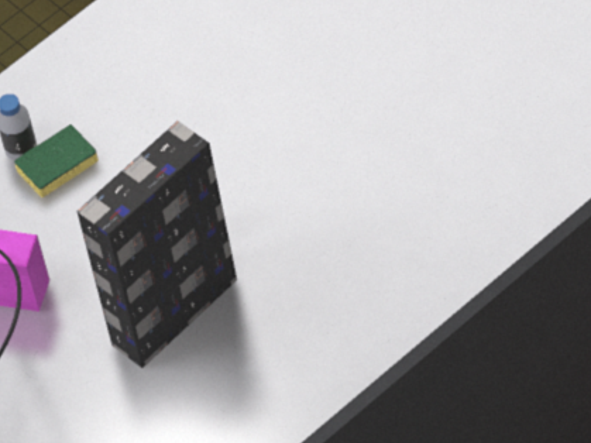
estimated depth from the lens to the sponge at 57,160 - 479 cm
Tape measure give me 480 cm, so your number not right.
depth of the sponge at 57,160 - 480 cm
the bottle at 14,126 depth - 478 cm
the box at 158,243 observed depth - 447 cm
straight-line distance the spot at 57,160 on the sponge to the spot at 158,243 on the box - 38 cm
